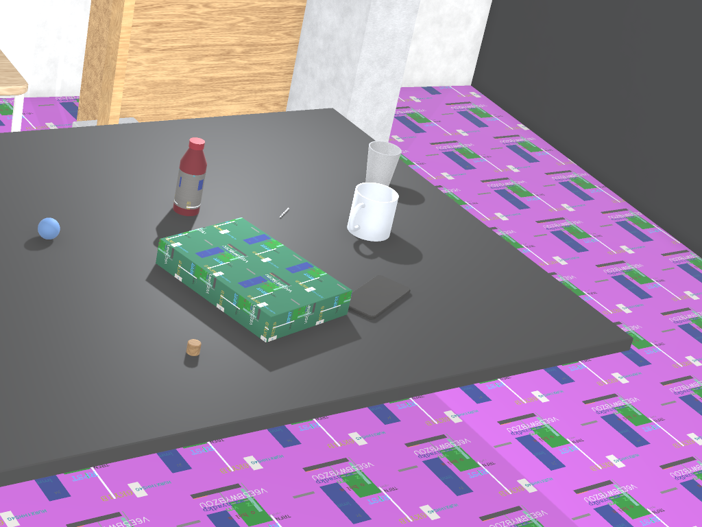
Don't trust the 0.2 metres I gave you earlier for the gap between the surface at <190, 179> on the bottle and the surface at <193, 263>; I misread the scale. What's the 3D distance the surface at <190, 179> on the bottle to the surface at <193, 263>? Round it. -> 0.3 metres
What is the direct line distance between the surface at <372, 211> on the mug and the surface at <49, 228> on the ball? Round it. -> 0.6 metres
